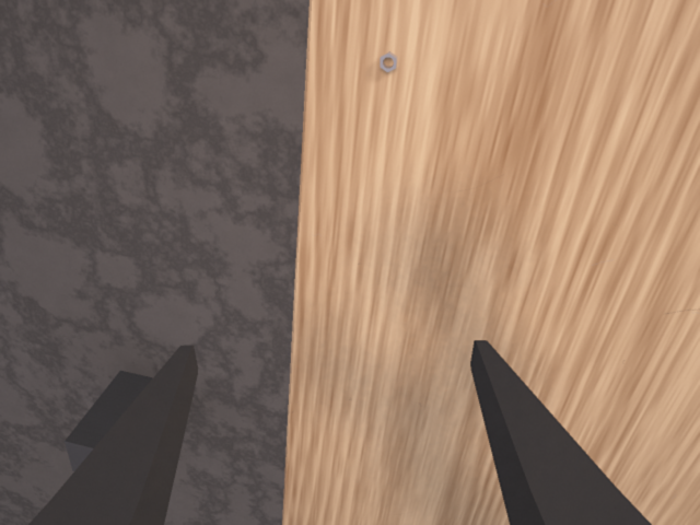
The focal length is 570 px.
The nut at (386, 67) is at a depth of 34.1 centimeters.
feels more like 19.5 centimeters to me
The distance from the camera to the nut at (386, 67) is 34.1 centimeters.
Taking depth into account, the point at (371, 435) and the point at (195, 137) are 98.7 centimeters apart.
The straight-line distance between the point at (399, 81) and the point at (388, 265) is 13.2 centimeters.
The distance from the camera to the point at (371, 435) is 51.8 centimeters.
